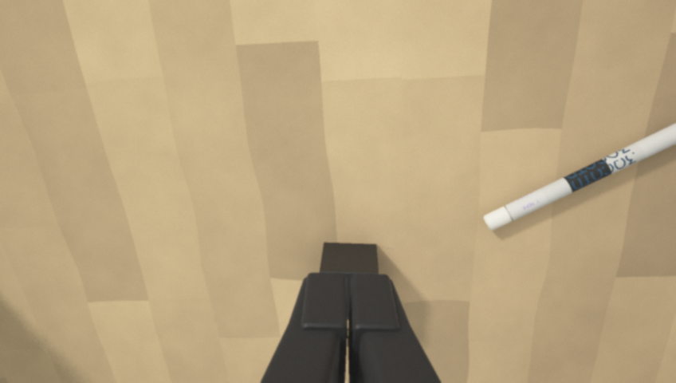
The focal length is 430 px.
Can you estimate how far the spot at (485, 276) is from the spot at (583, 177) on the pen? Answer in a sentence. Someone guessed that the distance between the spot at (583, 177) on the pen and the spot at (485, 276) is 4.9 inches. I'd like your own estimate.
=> They're about 3.1 inches apart.
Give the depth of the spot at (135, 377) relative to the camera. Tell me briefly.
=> Maybe 12.2 inches.
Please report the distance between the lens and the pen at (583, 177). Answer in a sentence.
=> I'd estimate 8.9 inches.
